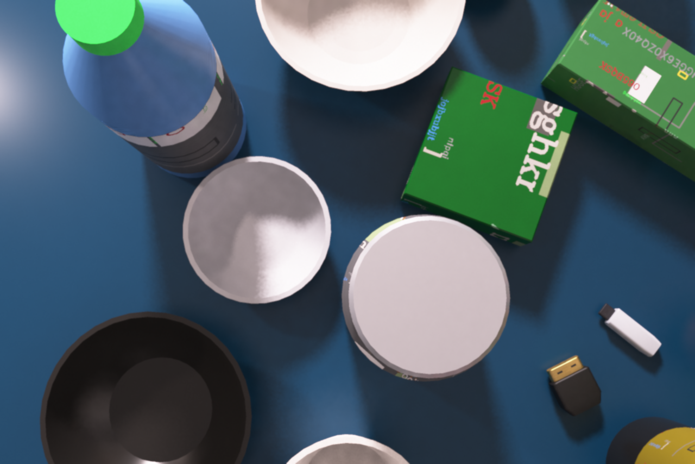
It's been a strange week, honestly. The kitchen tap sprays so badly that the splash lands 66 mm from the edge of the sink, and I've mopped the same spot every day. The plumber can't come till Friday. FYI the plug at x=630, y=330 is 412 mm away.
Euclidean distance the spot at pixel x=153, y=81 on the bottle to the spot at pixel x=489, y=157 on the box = 193 mm
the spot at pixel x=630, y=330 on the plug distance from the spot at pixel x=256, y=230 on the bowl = 221 mm
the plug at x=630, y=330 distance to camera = 412 mm
